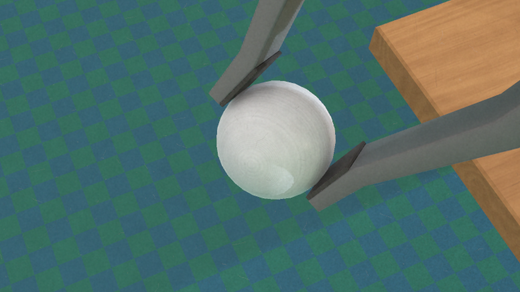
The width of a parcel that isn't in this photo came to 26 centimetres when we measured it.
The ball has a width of 4 centimetres.
